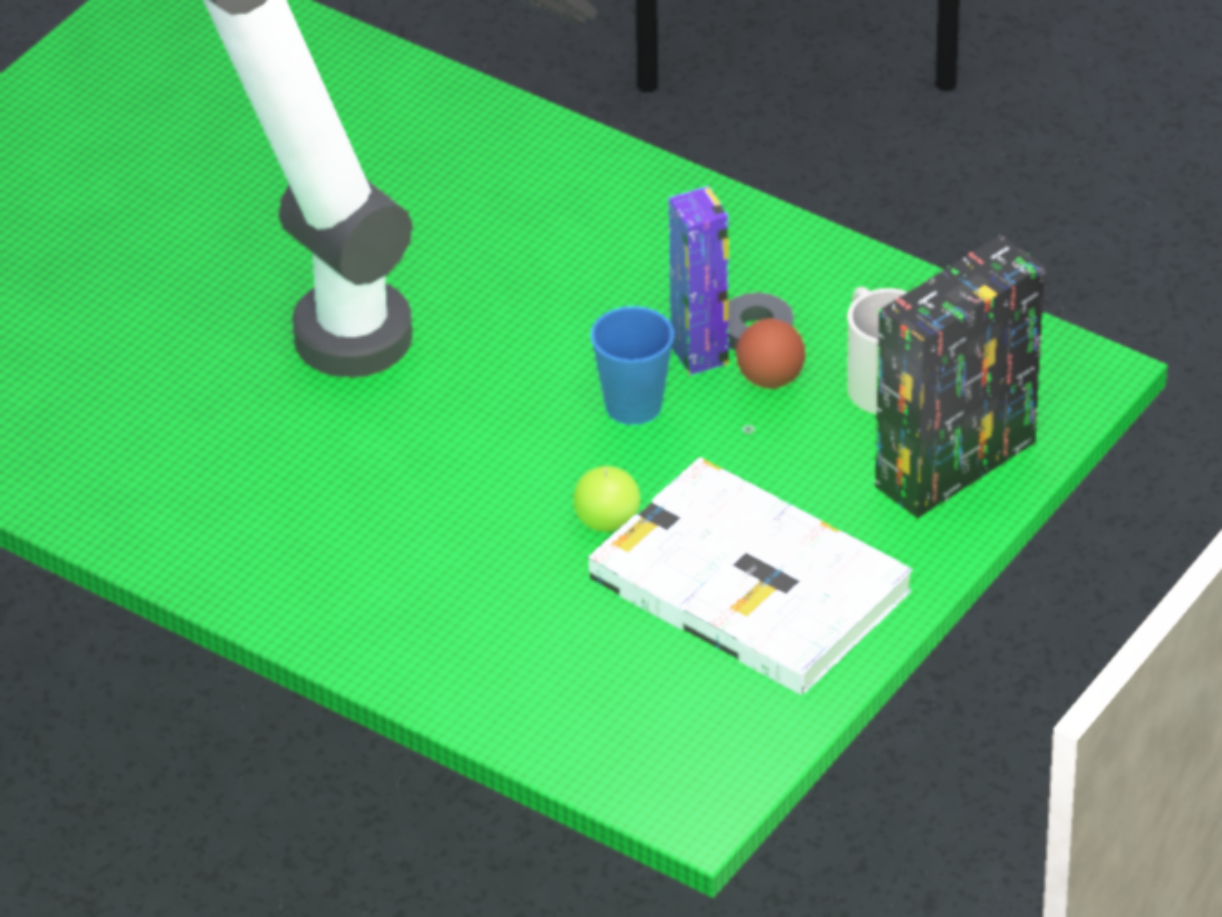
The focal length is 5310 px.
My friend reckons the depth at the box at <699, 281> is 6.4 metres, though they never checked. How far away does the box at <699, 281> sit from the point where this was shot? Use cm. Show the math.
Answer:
Actual size: about 5.6 cm
Edges: (670, 281), (728, 281)
Size in pixels = 728 - 670 = 58 px
Depth = focal length * actual size / size in pixels = 5310 * 5.6 / 58 = 512.7 cm
